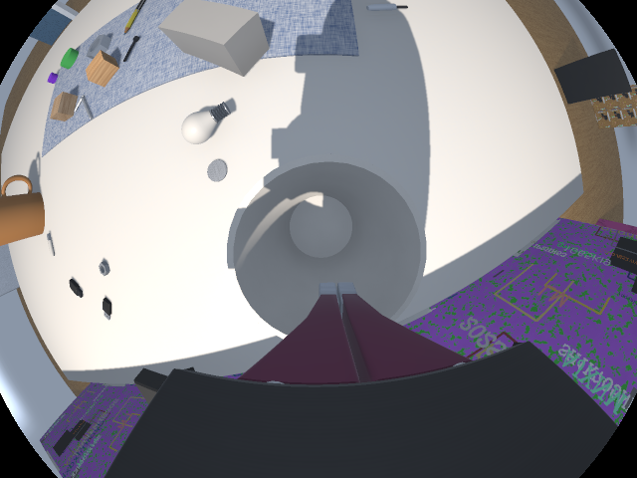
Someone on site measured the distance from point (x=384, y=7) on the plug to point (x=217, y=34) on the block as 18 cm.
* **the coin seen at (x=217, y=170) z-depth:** 17.4 cm
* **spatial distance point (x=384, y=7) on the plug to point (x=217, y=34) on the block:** 18 cm
